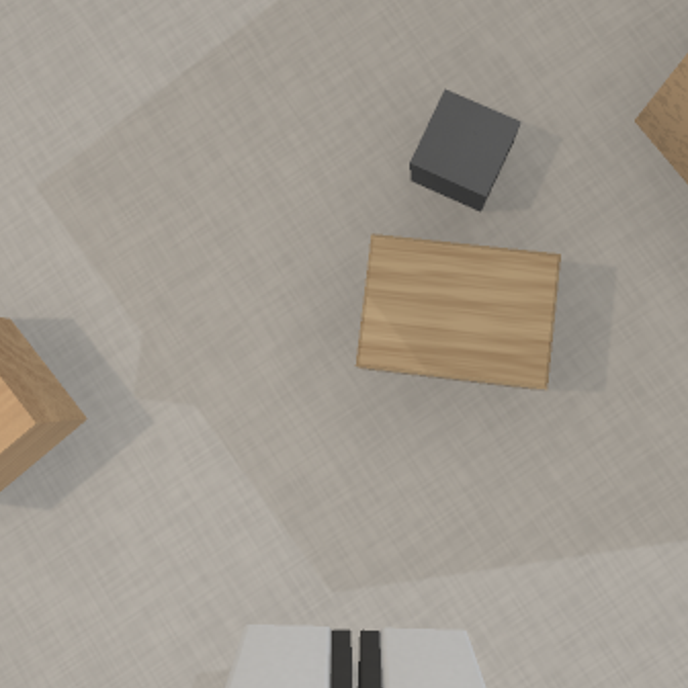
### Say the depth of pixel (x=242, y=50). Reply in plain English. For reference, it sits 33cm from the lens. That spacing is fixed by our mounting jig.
From what you told me, 33cm.

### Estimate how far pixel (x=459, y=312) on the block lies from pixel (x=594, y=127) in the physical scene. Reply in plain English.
It comes to 8.8cm.

